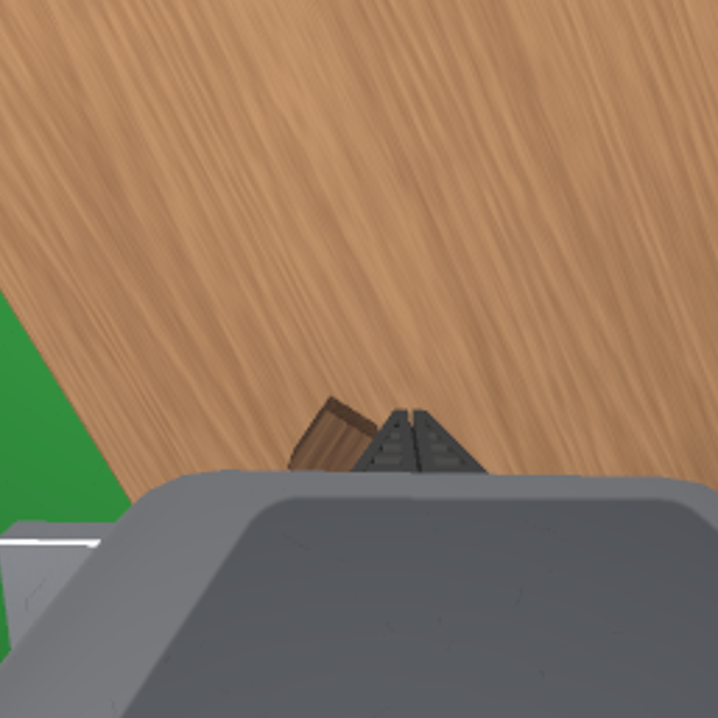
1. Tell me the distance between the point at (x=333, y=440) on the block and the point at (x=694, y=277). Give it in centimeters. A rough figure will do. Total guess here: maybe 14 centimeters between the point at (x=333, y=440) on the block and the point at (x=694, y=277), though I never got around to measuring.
15
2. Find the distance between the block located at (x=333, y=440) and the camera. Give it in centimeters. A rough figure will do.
22
